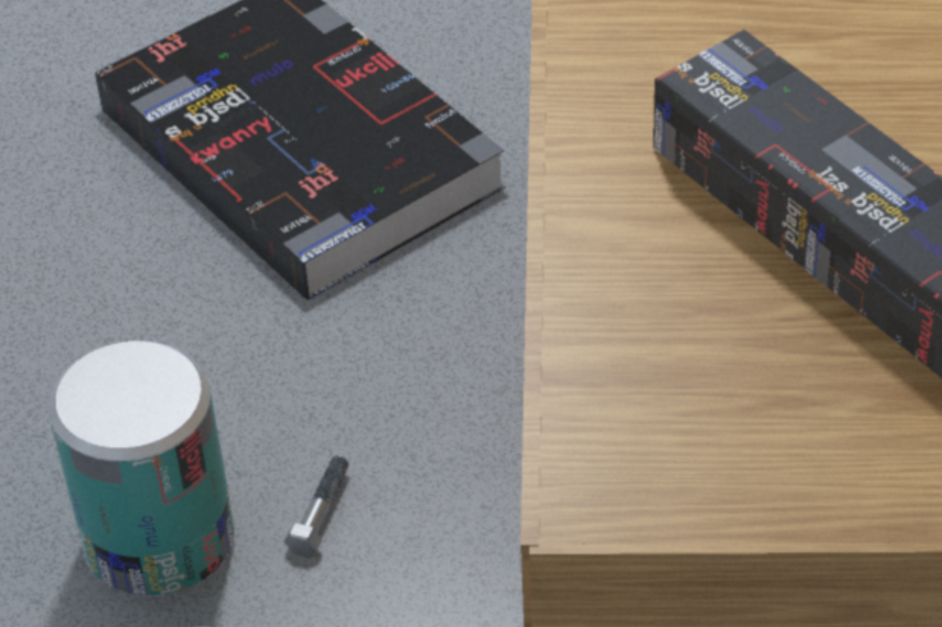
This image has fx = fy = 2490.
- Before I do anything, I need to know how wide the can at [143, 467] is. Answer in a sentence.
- I'd put it at 2.8 inches.
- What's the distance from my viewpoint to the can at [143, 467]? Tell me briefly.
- Estimated at 44.7 inches.
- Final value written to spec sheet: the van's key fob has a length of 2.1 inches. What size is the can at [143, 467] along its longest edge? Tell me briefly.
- 4.9 inches.
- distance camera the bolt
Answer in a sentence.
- It's 48.5 inches away.
